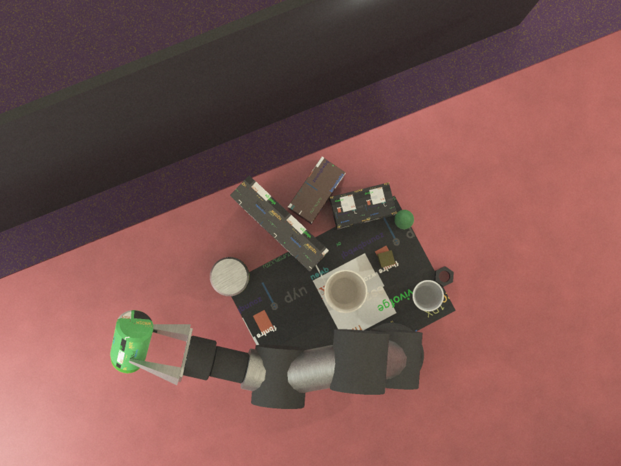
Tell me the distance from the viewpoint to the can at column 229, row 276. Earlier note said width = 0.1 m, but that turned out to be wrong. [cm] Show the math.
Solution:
Physical span ≈ 8.5 cm
Edges: (215, 290), (243, 262)
Span in the image = √((243 - 215)² + (290 - 262)²) = 40 px
Focal length ≈ 1010 px
Distance = focal length × physical span / span in the image = 1010 × 8.5 / 40 = 214.6 cm
